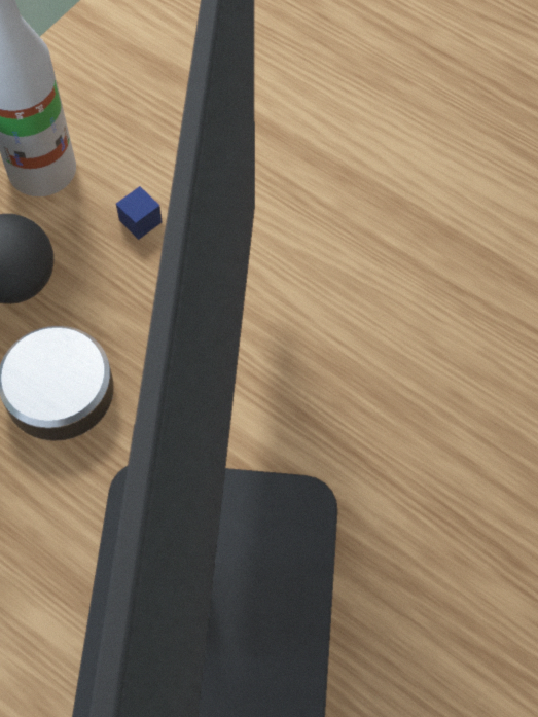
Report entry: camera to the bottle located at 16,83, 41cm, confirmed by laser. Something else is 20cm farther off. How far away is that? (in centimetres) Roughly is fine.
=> That would be 61cm.
